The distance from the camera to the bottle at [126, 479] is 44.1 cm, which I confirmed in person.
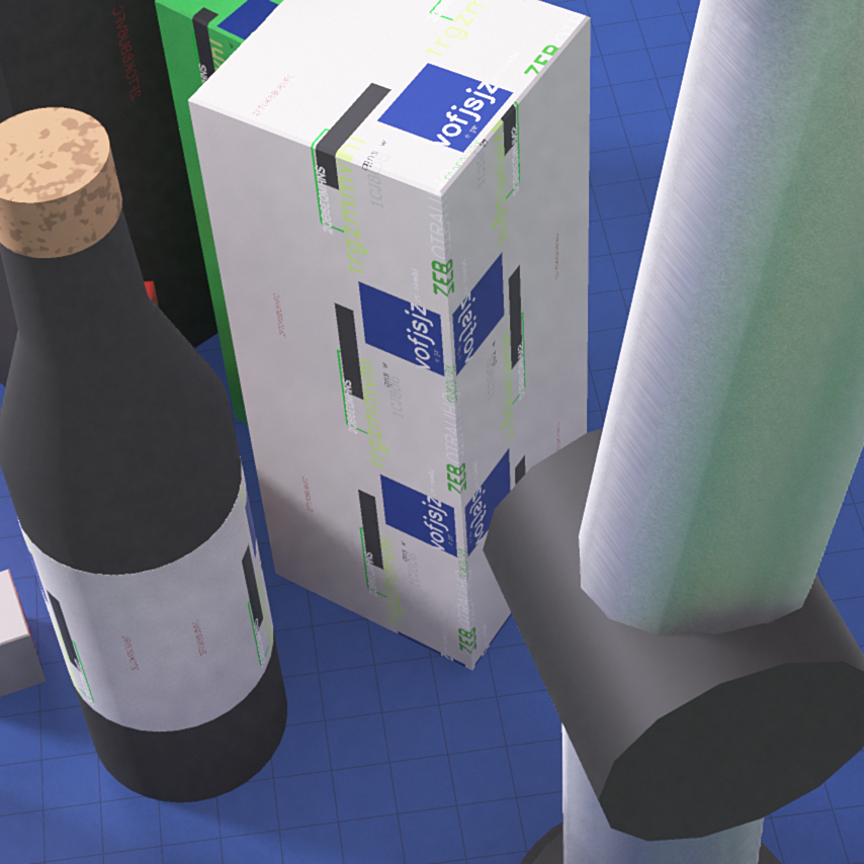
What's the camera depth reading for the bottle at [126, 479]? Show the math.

Distance = 44.1 cm (given)
Answer: 44.1 cm
